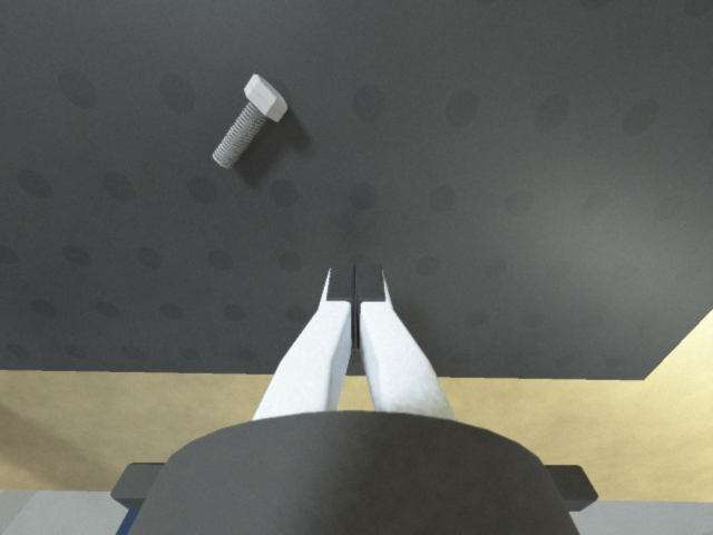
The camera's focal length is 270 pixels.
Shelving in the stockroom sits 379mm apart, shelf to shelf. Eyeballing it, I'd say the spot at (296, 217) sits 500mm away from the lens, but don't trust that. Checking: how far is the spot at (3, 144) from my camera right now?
~108mm.
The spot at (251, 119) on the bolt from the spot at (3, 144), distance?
~105mm.
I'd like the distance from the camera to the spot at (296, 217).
~126mm.
